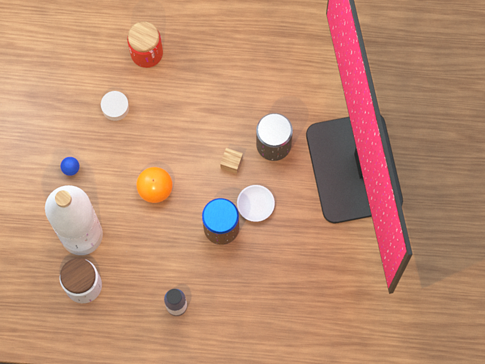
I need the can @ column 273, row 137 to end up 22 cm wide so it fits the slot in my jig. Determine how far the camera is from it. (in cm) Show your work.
Physical size ≈ 7.1 cm
Edge pixels: (256, 136), (291, 137)
Apparent size = √((291 - 256)² + (137 - 136)²) = 35 px
Focal length ≈ 1470 px
Distance from the camera = focal length × physical size / apparent size = 1470 × 7.1 / 35 = 298.2 cm
